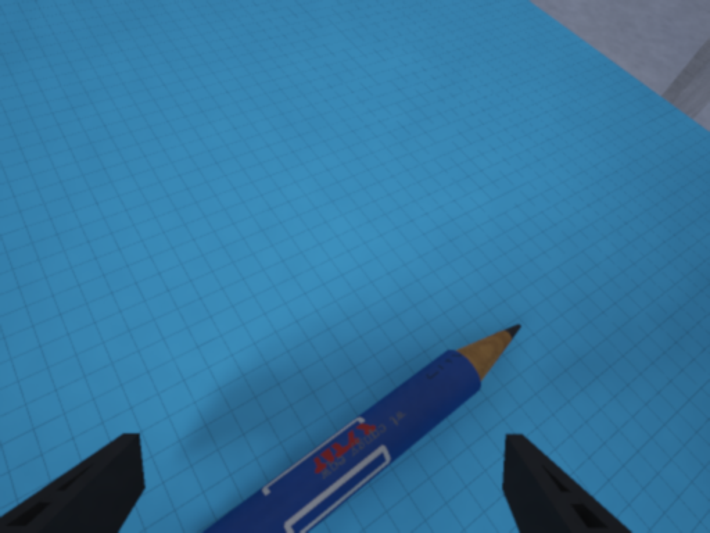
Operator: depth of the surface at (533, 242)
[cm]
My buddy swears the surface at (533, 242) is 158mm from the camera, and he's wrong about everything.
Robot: The depth is 19.6 cm.
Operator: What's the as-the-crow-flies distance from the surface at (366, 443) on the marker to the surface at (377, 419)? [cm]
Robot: Just about 0.7 cm.
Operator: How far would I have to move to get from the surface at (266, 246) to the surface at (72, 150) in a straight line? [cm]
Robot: I get 9.2 cm.
